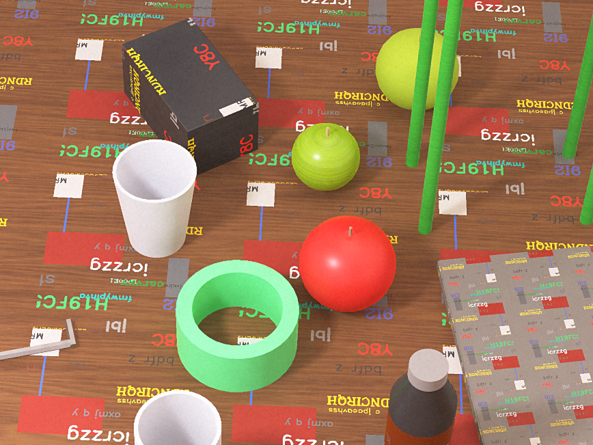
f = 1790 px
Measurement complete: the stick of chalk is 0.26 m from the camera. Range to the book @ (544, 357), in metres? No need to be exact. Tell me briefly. Along the camera's viewing axis, the book @ (544, 357) is 1.5 m out.
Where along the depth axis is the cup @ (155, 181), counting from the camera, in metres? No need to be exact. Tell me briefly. The z-distance from the camera to the cup @ (155, 181) is 1.6 m.
